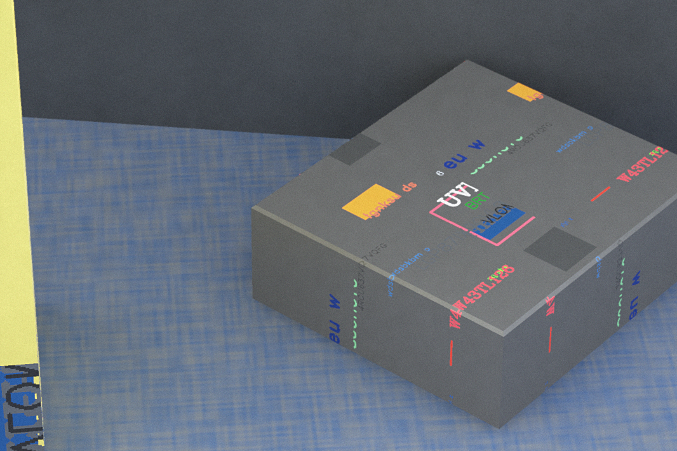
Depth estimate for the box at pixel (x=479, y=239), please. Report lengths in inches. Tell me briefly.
It's about 27.2 inches away.
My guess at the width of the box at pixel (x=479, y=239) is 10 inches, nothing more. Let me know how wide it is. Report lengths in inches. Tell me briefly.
Approximately 3.4 inches.
